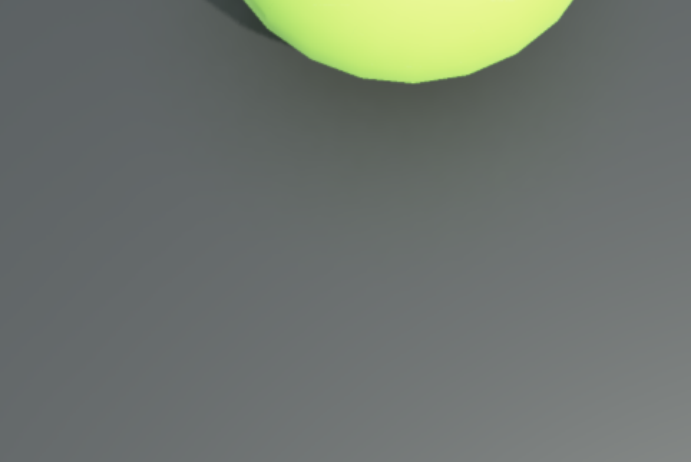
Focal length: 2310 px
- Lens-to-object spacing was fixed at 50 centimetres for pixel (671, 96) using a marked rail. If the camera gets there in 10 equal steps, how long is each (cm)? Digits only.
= 5
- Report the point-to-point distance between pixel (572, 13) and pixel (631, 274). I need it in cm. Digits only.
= 5.9
